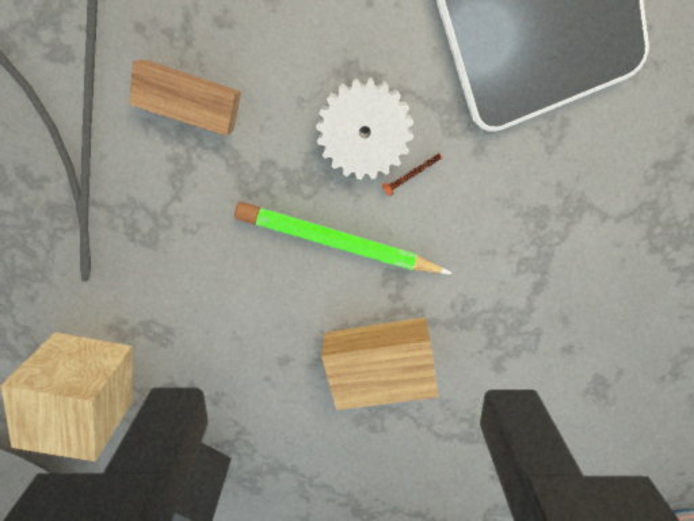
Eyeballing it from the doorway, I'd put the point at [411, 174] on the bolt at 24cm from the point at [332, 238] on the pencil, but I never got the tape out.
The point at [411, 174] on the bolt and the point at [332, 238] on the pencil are 5cm apart.
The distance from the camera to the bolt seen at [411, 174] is 21cm.
